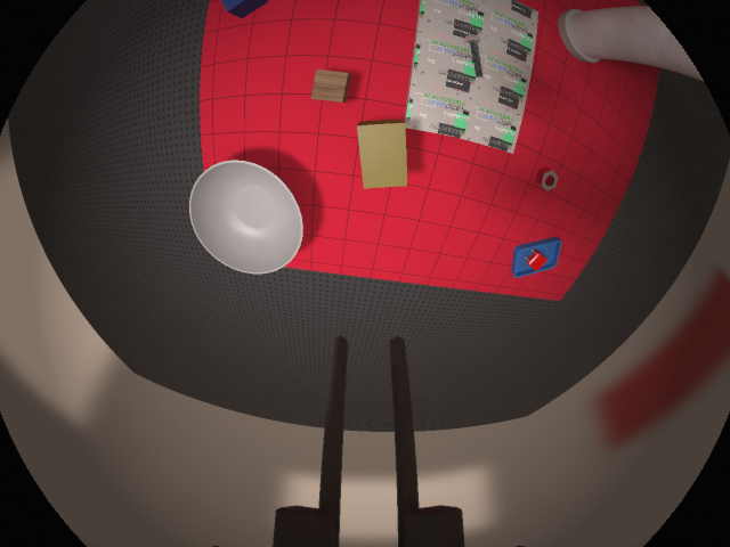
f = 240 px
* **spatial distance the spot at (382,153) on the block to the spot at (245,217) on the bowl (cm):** 24.2
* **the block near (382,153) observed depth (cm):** 23.5
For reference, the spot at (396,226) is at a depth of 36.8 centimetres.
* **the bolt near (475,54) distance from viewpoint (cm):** 18
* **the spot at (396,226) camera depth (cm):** 36.8
